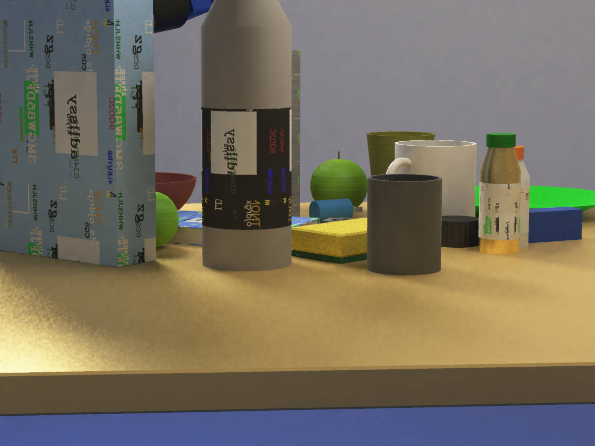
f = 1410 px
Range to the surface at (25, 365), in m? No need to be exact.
That's 0.96 meters.

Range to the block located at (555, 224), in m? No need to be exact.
1.54 meters.

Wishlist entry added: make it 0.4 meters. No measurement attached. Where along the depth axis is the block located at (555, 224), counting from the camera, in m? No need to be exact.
It's roughly 1.54 meters from the lens.

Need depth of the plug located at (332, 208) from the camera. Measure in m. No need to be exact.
Roughly 1.68 meters from the viewpoint.

